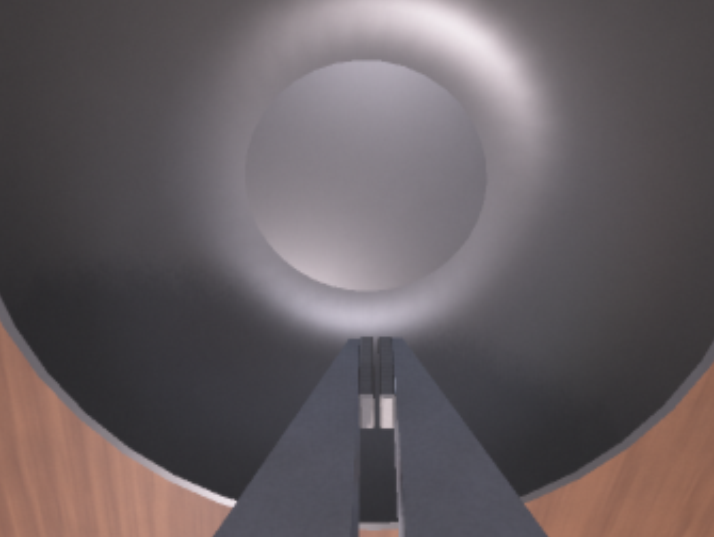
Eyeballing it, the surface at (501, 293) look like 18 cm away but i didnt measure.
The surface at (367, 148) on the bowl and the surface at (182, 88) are 5.4 cm apart.
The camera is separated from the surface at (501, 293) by 18.5 cm.
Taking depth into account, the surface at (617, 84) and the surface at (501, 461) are 11 cm apart.
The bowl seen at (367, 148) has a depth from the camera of 17 cm.
